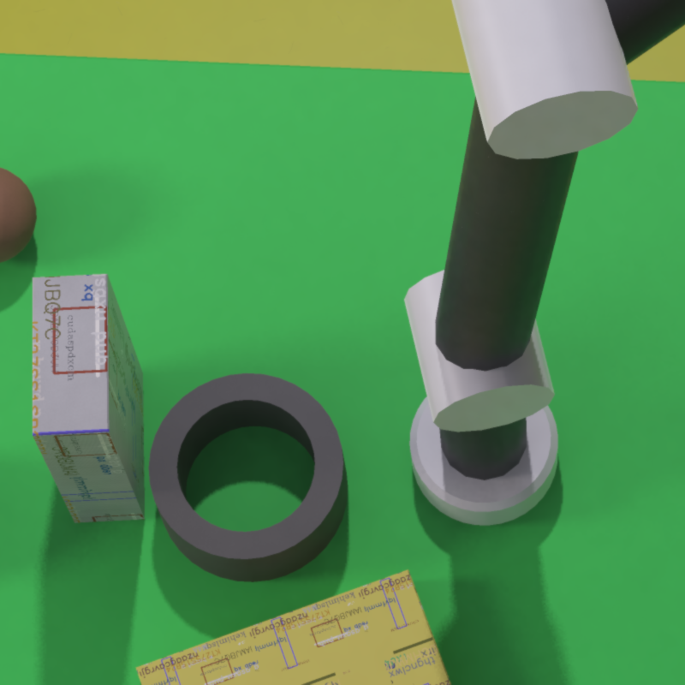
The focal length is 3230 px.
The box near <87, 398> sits 1.7 m from the camera.
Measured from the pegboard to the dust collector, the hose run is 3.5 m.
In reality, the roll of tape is 0.1 m wide.
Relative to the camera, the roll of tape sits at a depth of 1.8 m.
